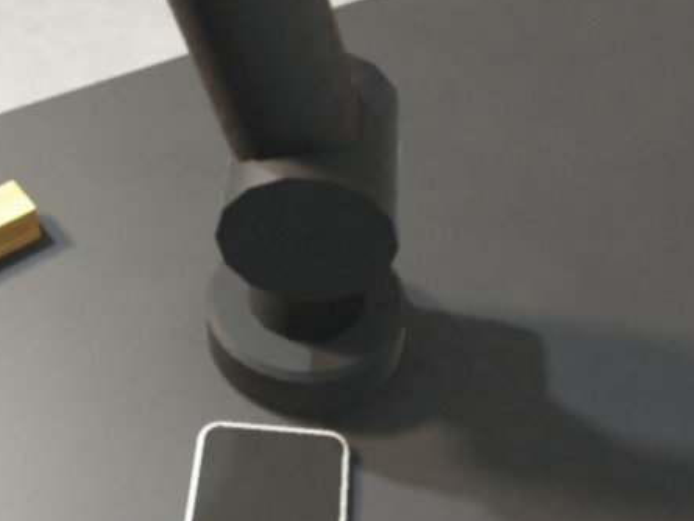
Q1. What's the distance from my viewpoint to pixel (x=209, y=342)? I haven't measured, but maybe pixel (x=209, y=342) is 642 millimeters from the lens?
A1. 600 millimeters.

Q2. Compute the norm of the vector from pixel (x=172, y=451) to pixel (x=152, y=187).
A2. 192 millimeters.

